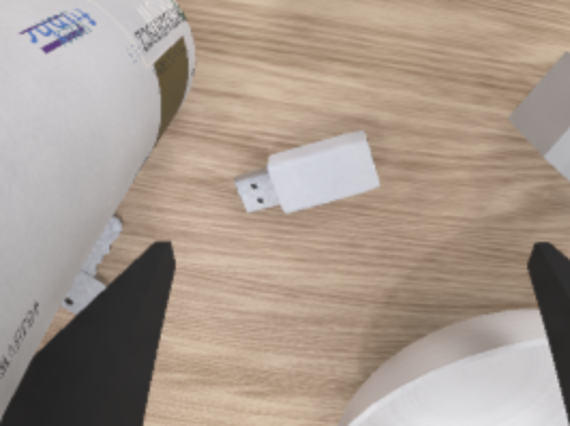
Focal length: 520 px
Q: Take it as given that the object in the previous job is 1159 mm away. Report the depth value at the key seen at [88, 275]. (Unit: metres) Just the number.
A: 0.191
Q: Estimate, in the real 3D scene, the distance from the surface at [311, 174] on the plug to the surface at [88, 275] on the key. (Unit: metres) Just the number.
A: 0.098
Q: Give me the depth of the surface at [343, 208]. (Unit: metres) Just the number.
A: 0.174
